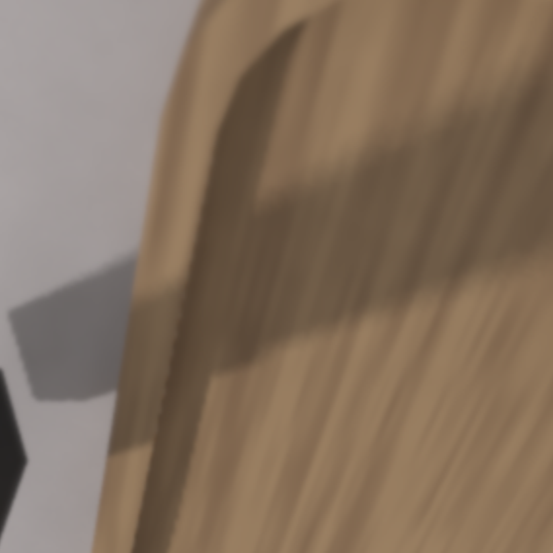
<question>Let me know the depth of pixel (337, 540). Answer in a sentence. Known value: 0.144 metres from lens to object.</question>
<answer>The range from the camera to pixel (337, 540) is 0.144 metres.</answer>
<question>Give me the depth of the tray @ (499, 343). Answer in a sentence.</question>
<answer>The camera depth at the tray @ (499, 343) is 0.115 metres.</answer>
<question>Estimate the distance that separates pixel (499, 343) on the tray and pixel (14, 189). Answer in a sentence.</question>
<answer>The vector from pixel (499, 343) on the tray to pixel (14, 189) has a length of 0.057 metres.</answer>
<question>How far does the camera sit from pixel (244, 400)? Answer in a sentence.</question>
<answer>The distance between the lens and pixel (244, 400) is 0.125 metres.</answer>
